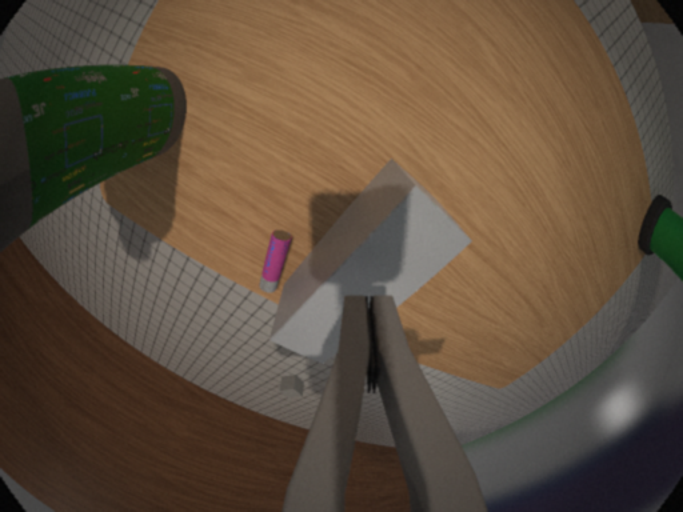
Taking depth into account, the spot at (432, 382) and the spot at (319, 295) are 266 millimeters apart.
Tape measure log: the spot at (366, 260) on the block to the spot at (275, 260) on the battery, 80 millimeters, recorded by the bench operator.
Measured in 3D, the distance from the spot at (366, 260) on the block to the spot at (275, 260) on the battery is 80 millimeters.
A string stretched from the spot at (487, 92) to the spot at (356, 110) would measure 88 millimeters.
